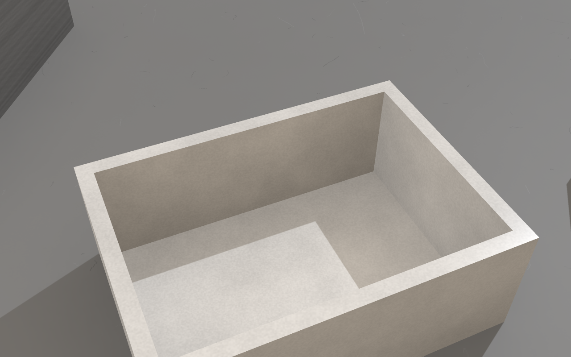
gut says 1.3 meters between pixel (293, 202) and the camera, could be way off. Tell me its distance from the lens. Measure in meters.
0.269
